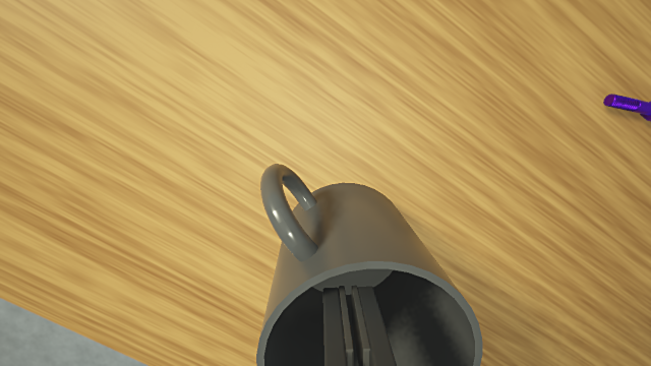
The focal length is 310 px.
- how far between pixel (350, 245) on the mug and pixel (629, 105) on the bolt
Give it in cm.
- Around 21.1 centimetres, point to point.
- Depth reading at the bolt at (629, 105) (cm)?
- The camera is 19.8 centimetres from the bolt at (629, 105).
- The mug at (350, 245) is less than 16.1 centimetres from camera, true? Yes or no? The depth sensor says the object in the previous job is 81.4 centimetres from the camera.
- yes
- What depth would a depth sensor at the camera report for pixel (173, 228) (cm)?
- The camera is 21.9 centimetres from pixel (173, 228).
